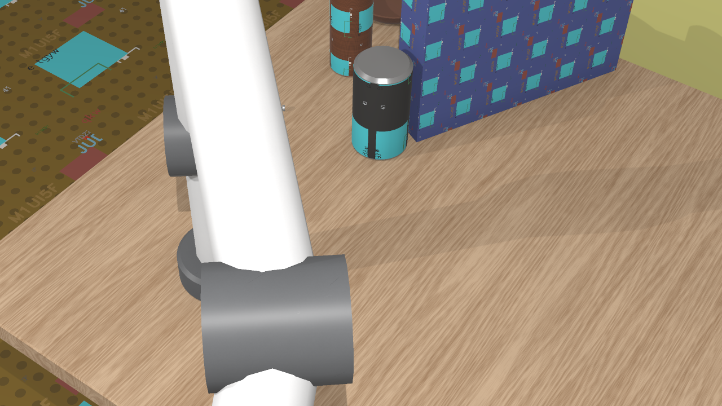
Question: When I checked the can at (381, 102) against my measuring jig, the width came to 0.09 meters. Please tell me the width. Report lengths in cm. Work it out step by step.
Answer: True size = 9.0 cm, as given
So the width is 9.0 cm.
